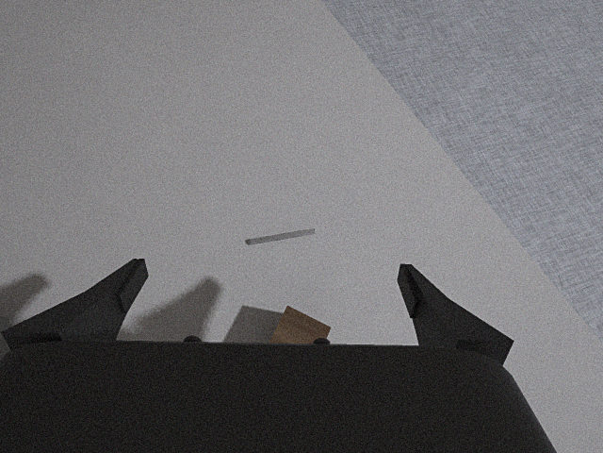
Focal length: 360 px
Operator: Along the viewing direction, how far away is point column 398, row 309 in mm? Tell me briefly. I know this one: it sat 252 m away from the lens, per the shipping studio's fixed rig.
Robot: It looks closer to 252mm, so I'd double-check that 252 m.
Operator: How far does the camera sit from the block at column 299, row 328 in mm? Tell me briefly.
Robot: About 211mm.
